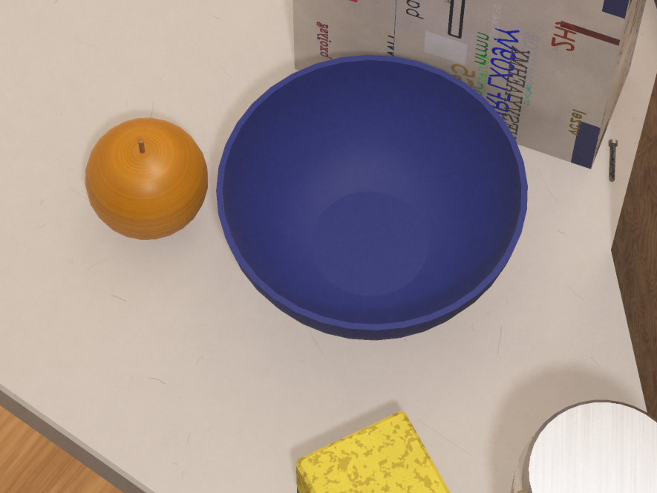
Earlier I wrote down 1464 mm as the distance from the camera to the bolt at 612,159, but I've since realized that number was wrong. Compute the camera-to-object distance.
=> 1095 mm
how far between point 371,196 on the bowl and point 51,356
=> 177 mm
